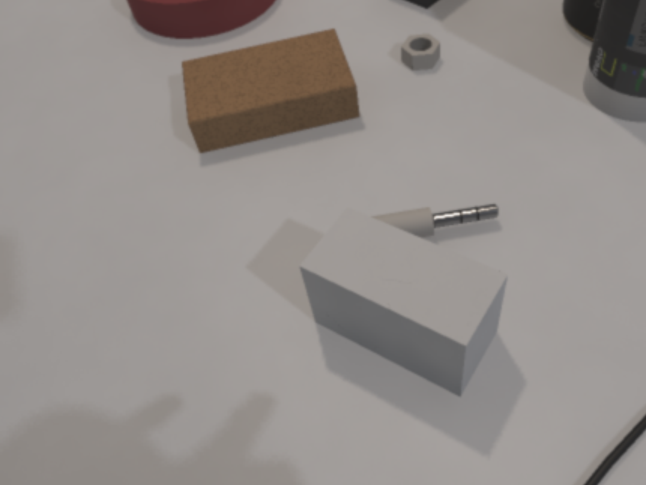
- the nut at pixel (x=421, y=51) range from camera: 0.341m.
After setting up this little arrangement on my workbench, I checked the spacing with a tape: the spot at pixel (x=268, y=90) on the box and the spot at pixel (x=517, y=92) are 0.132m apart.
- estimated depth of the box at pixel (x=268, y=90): 0.317m.
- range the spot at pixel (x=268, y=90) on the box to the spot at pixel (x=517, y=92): 0.132m.
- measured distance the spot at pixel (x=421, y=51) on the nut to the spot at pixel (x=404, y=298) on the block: 0.184m.
